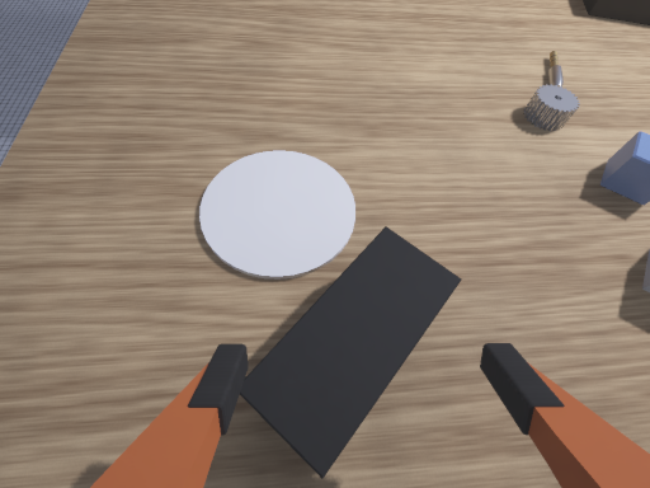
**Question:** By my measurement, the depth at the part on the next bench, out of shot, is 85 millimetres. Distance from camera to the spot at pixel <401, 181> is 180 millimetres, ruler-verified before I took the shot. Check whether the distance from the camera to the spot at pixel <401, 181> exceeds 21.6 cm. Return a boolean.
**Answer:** False

